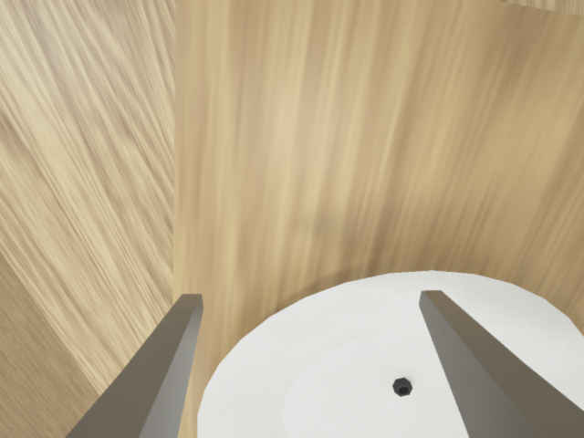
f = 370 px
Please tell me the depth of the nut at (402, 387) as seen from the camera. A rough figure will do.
About 0.22 m
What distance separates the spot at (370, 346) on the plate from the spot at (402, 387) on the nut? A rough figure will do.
About 0.04 m
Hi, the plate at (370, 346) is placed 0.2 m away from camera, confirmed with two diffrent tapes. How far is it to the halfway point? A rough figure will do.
0.1 m
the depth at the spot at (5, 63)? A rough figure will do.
About 0.14 m
